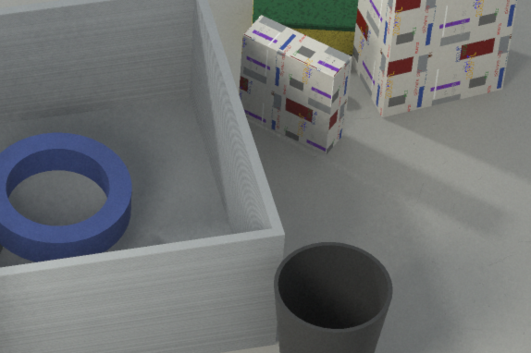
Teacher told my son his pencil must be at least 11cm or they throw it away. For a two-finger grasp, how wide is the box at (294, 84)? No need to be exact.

Roughly 9cm

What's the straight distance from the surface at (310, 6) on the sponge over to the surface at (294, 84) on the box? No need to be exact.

Roughly 12cm

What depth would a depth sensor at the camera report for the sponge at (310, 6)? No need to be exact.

Roughly 209cm

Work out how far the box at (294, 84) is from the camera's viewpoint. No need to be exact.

Roughly 199cm

